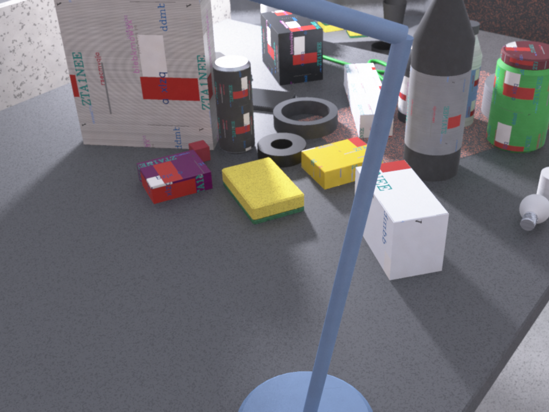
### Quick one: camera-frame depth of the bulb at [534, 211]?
80.5 centimetres

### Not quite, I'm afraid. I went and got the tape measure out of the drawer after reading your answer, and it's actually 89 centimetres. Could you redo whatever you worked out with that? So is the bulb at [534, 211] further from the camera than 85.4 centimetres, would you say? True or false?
true

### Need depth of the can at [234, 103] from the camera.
105.6 centimetres

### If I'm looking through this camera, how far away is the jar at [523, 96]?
102.2 centimetres

